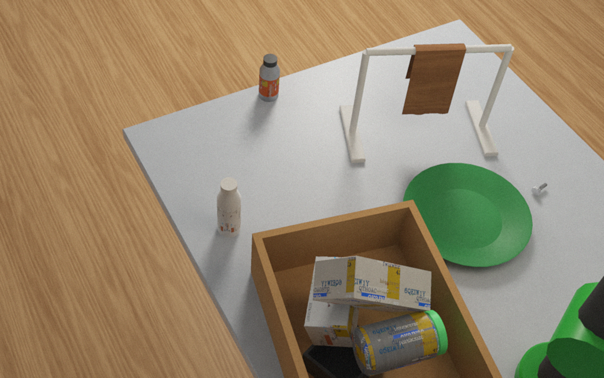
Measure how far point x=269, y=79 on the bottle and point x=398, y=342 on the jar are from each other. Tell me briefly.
Roughly 68.8 cm.
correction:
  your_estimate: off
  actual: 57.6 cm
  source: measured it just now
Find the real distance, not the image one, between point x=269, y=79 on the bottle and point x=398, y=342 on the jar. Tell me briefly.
I get 57.6 cm.
